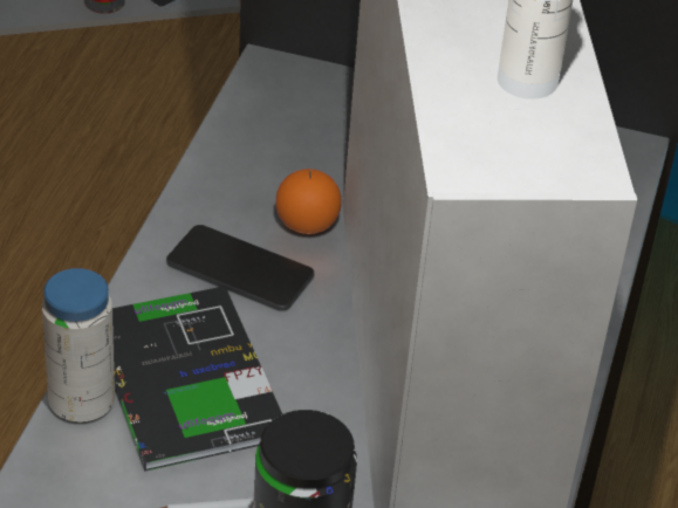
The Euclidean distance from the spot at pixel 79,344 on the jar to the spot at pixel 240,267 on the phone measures 1 foot.
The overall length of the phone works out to 0.5 feet.
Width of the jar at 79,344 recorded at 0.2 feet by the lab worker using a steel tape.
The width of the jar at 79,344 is 0.2 feet.
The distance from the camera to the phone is 6.1 feet.
